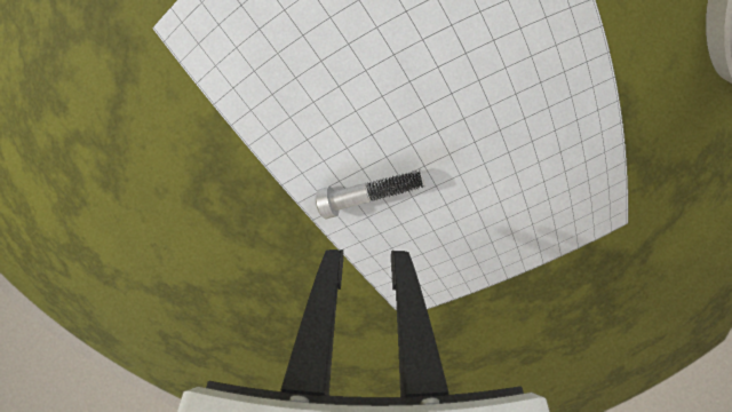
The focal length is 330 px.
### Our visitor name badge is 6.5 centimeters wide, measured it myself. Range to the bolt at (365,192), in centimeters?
18.4 centimeters

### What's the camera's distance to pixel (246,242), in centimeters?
23.3 centimeters

